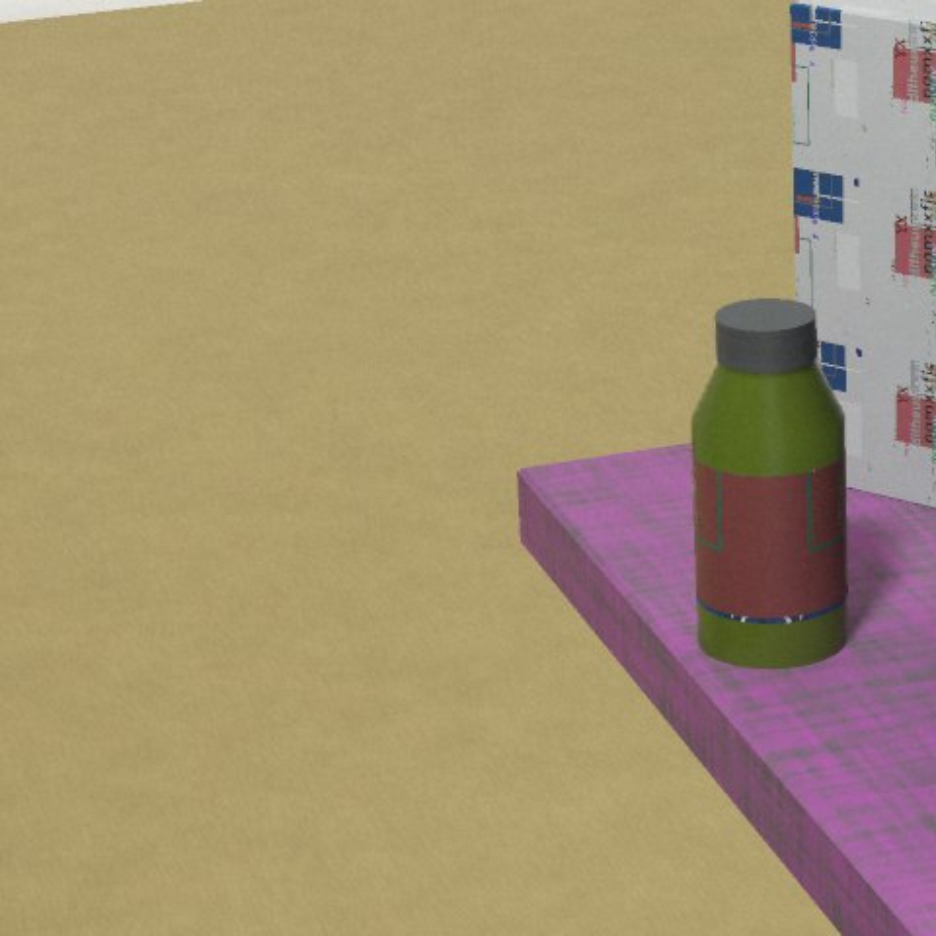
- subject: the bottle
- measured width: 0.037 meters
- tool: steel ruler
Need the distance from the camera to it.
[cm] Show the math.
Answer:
Physical size ≈ 3.7 cm (from the question)
Opposite edges: (694, 484), (846, 482)
Size in pixels = √((846 - 694)² + (484 - 482)²) = 152 px
Focal length ≈ 3740 px
Distance from the camera = focal length · physical size / size in pixels = 3740 · 3.7 / 152 = 91.0 cm
